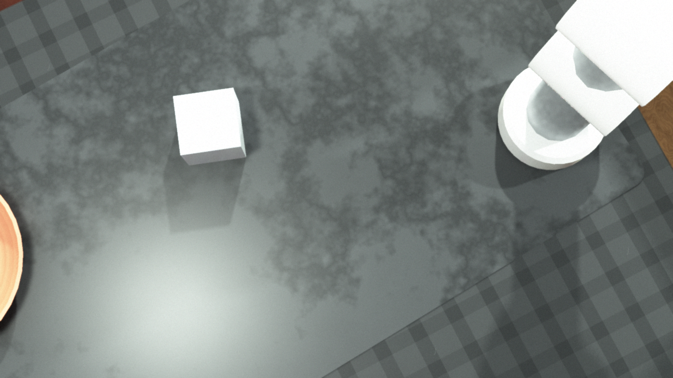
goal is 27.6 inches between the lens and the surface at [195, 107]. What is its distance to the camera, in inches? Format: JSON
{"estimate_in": 30.4}
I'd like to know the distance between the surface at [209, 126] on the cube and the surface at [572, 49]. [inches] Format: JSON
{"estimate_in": 11.2}
